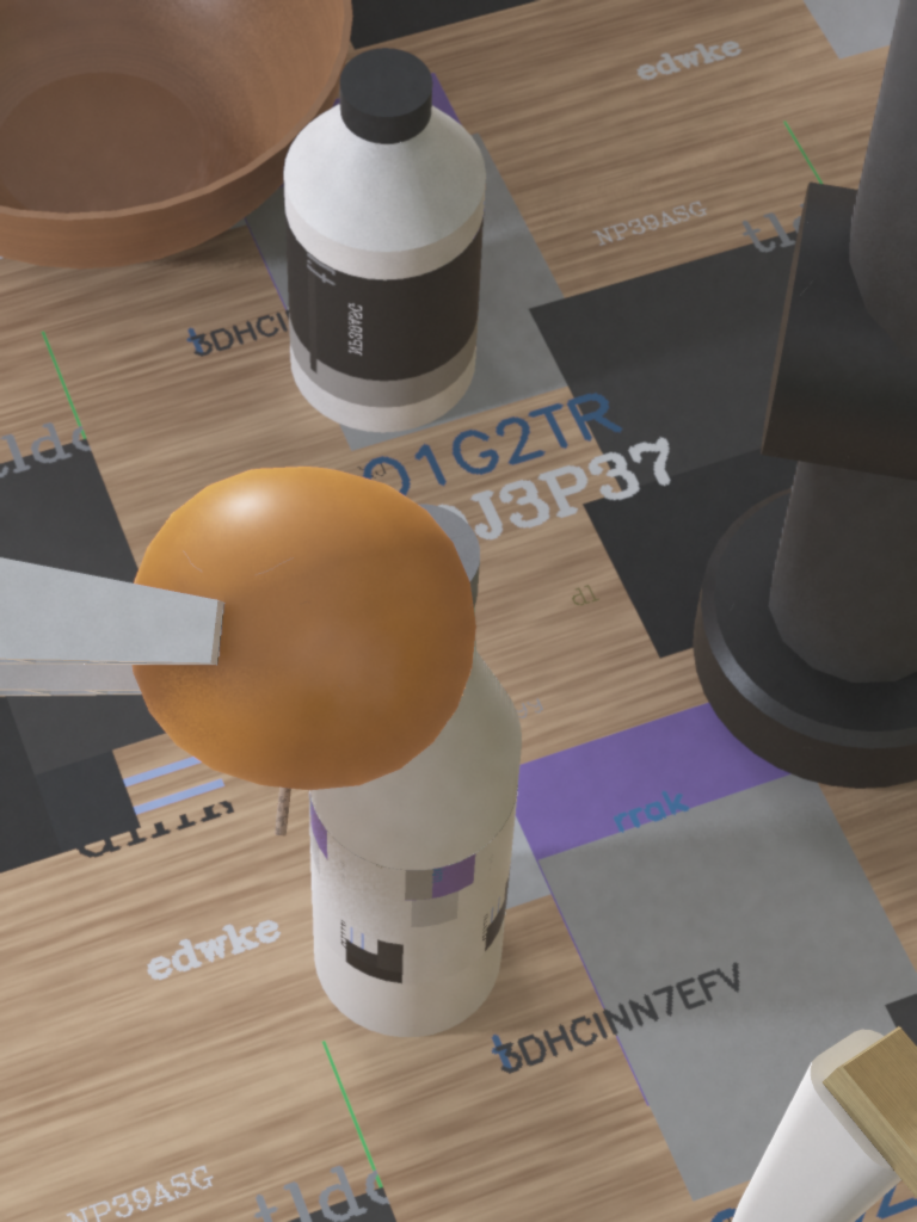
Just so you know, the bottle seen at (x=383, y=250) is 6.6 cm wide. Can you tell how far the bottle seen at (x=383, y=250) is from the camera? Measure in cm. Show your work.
Physical span ≈ 6.6 cm, as given
Endpoints: (287, 239), (481, 239)
Span in the image = 481 − 287 = 194 px
Focal length ≈ 2820 px
Depth = focal length × physical span ÷ span in the image = 2820 × 6.6 ÷ 194 = 95.9 cm
